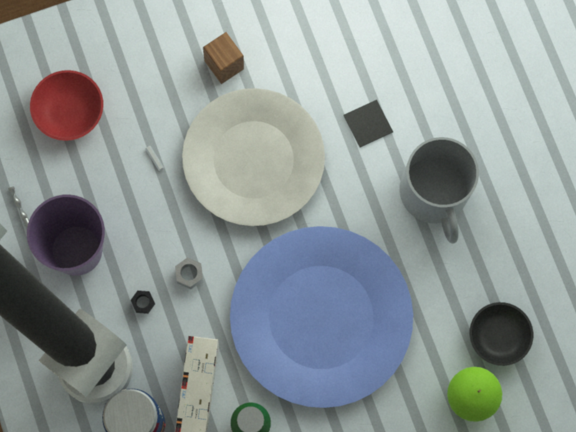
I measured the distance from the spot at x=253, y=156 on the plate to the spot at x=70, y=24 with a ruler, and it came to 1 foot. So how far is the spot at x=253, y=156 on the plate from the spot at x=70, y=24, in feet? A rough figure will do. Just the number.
1
